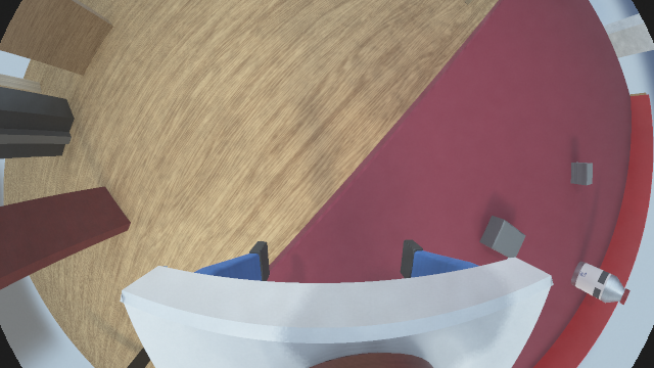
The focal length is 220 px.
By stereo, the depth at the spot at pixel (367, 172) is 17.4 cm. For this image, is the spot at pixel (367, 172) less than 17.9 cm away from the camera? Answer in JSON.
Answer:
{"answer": true}
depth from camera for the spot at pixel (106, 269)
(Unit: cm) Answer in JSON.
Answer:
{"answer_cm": 91.5}
